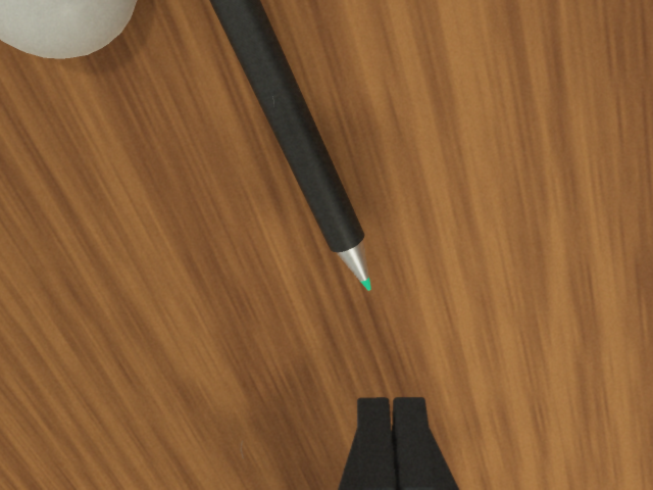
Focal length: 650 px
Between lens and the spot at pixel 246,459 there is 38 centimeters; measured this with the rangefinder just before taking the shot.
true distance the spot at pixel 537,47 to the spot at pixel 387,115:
6 centimeters
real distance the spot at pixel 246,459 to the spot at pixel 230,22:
25 centimeters
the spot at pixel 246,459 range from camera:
38 centimeters
